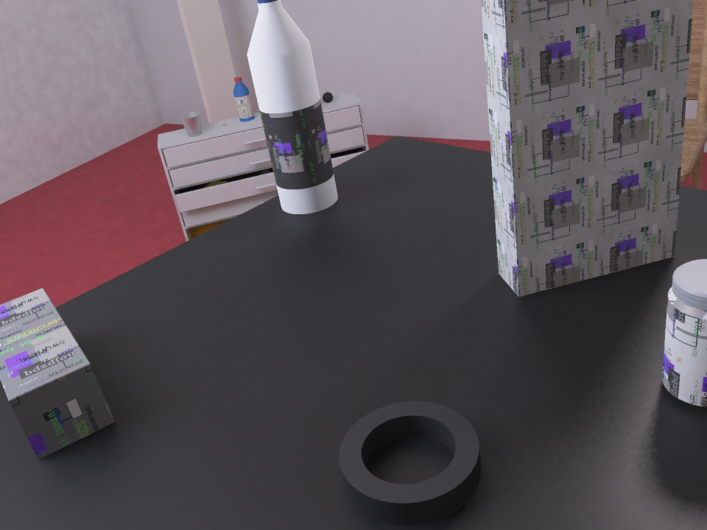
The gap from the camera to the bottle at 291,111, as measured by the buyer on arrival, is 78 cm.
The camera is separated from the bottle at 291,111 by 78 cm.
